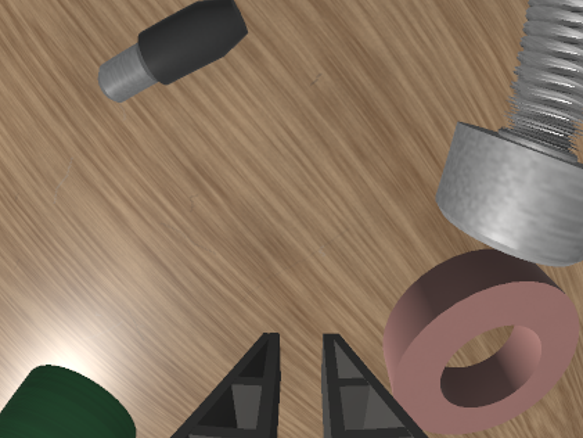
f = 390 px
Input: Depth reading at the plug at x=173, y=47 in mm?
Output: 74 millimetres
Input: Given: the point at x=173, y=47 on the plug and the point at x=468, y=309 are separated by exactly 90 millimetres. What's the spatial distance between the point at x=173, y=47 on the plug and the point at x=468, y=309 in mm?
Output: 90 millimetres
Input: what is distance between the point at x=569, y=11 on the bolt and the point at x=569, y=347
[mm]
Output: 92 millimetres
